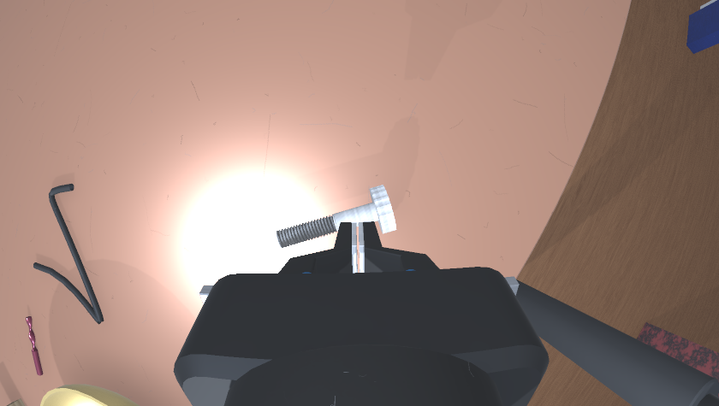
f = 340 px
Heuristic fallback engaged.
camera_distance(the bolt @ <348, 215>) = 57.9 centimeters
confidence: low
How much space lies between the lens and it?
20.2 centimeters
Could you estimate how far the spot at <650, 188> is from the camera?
106.5 centimeters
